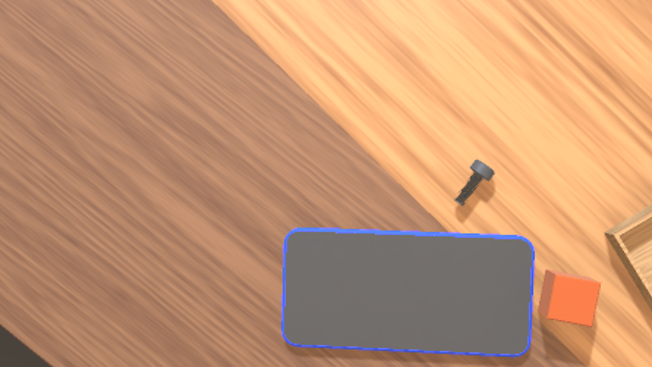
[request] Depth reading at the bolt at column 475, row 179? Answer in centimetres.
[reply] 36.4 cm
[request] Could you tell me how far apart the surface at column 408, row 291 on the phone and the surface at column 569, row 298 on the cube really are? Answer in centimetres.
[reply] 9.8 cm
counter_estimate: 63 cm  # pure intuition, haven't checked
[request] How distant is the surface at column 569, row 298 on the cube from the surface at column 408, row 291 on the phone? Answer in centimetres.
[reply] 9.8 cm
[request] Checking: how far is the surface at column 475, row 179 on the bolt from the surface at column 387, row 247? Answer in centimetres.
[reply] 7 cm
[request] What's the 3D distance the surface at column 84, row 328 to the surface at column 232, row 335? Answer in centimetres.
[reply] 10.2 cm
